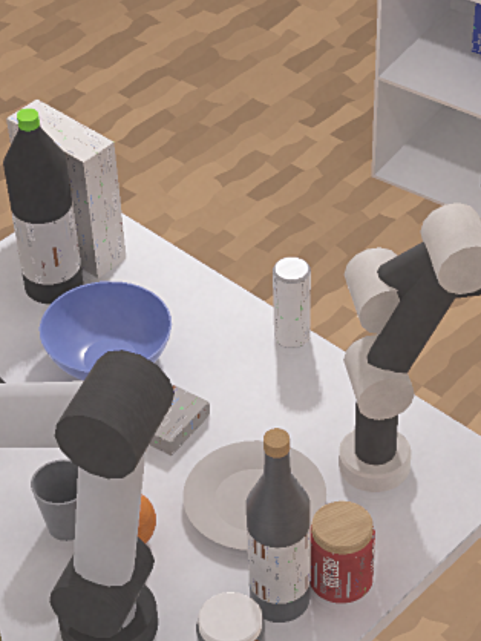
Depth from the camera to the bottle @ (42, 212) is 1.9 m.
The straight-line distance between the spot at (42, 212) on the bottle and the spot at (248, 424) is 0.34 m.
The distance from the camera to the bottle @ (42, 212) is 1.9 m.
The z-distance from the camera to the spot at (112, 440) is 1.36 m.
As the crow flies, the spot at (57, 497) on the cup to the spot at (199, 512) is 0.15 m.
